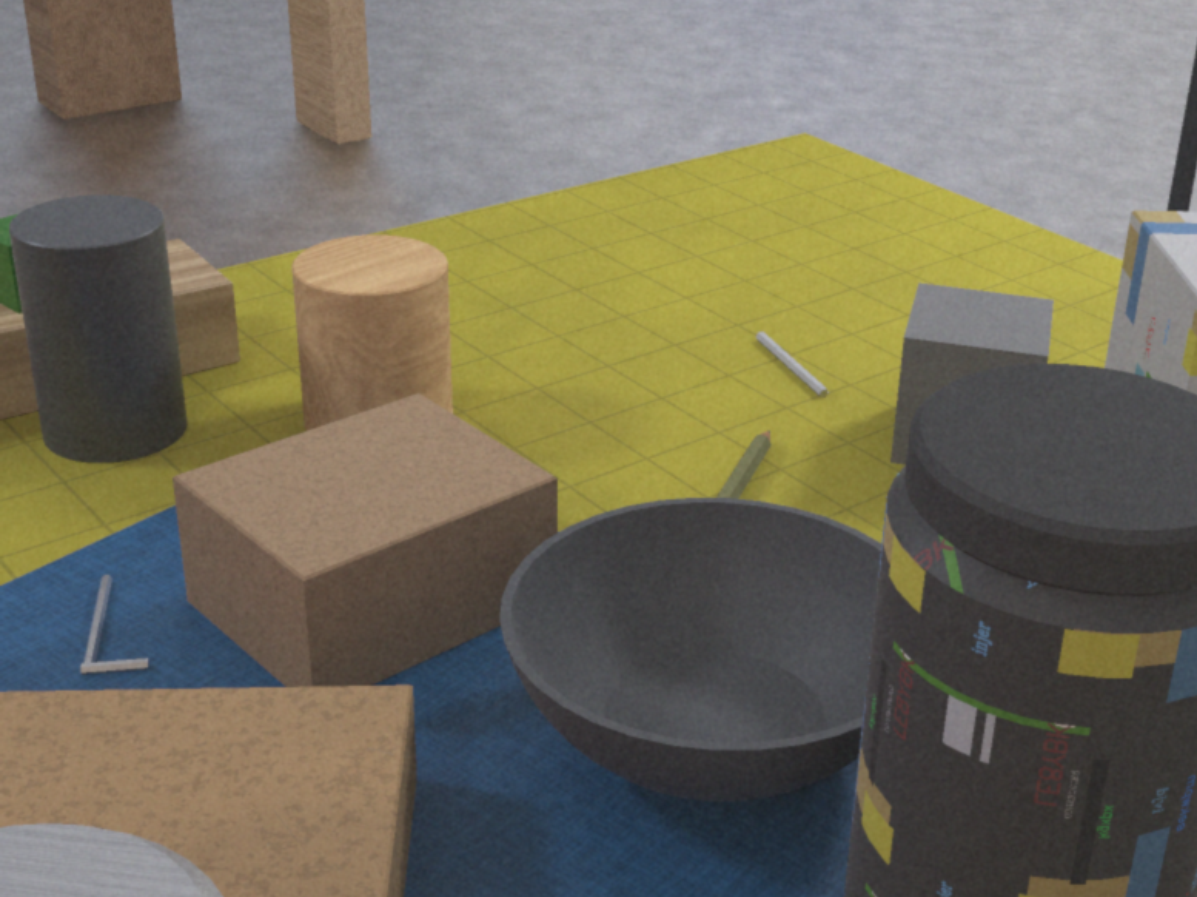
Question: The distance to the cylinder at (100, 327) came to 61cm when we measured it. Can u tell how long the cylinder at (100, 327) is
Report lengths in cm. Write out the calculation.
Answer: Distance ≈ 61.0 cm (as stated)
Edges: (83, 197), (116, 461)
Size in pixels = √((116 − 83)² + (461 − 197)²) = 266 px
Focal length ≈ 1690 px
True size = distance × size in pixels / focal length = 61.0 × 266 / 1690 = 9.6 cm
